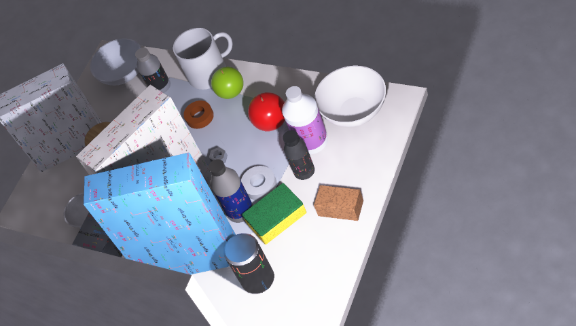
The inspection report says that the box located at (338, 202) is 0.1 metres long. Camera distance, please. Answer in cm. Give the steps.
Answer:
Real size = 10.0 cm (given)
Opposite edges: (315, 200), (361, 205)
Apparent size = sqrt((361 - 315)^2 + (205 - 200)^2) = 46 px
Focal length: about 960 px
Depth = focal length * real size / apparent size = 960 * 10.0 / 46 = 208.7 cm
